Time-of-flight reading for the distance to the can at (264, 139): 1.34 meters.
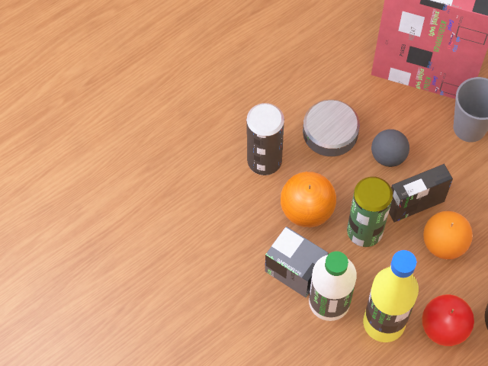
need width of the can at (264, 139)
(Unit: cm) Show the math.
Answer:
Distance ≈ 134.0 cm (given)
Edges: (247, 139), (282, 139)
Apparent size = 282 − 247 = 35 px
Focal length ≈ 1110 px
Actual size = distance × apparent size ÷ focal length = 134.0 × 35 ÷ 1110 = 4.2 cm
